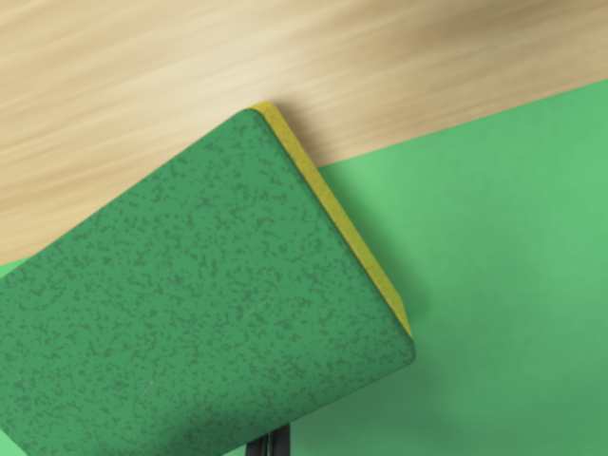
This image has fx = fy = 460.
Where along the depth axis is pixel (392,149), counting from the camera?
12.6 cm.
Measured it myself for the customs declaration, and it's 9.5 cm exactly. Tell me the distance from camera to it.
9.5 cm.
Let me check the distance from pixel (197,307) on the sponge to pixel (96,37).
5.8 cm.
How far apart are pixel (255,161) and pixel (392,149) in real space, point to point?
3.3 cm.
